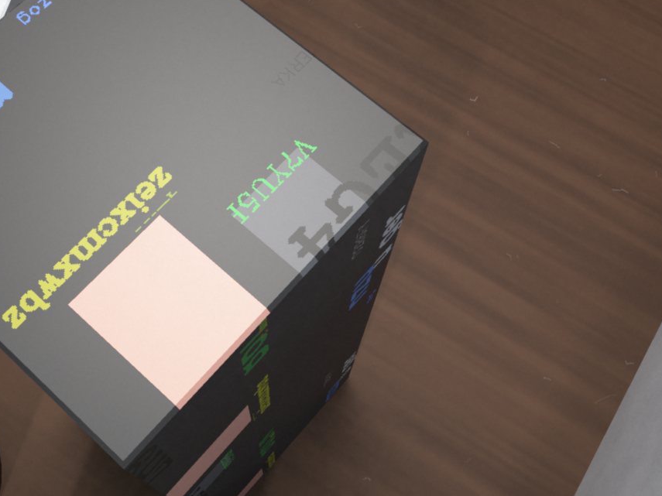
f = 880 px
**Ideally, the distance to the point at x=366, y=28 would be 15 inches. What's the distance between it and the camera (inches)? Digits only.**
15.3

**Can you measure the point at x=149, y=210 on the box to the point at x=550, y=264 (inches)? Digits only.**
9.6

